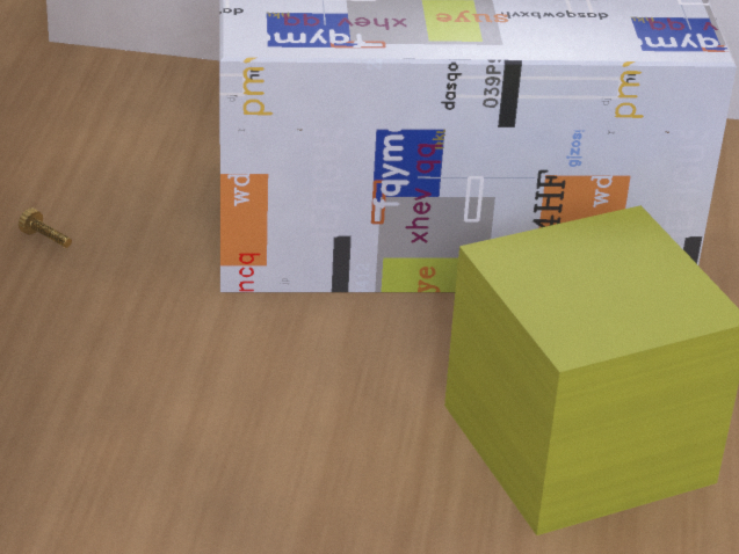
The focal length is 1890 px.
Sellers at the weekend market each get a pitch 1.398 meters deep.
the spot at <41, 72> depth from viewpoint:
0.589 meters
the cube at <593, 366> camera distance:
0.409 meters
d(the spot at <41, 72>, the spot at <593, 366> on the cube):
0.249 meters
